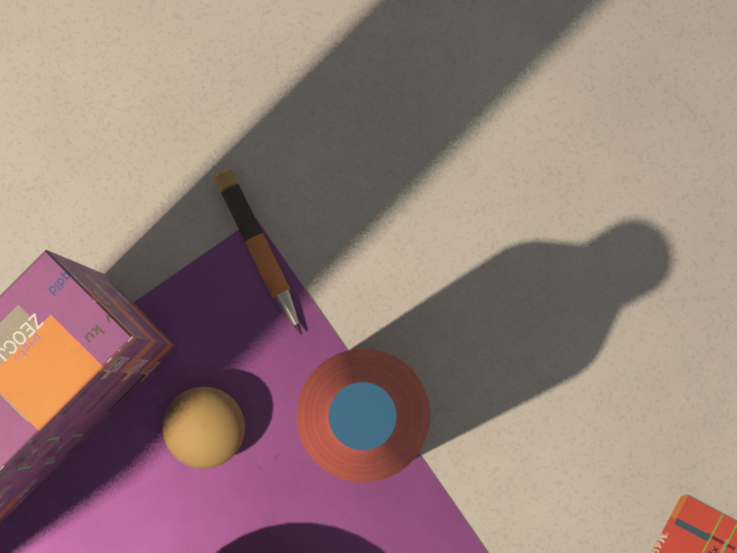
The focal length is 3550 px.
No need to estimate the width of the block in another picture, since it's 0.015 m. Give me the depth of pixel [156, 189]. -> 1.74 m.
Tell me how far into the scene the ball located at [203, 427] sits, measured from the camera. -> 1.7 m.
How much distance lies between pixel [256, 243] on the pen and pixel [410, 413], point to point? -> 0.17 m.
